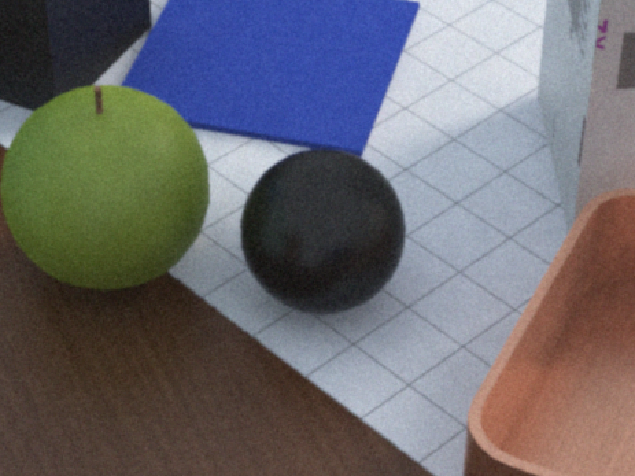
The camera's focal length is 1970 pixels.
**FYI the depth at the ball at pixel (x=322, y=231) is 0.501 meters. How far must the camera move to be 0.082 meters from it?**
0.419 meters

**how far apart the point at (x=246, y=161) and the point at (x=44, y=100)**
0.064 meters

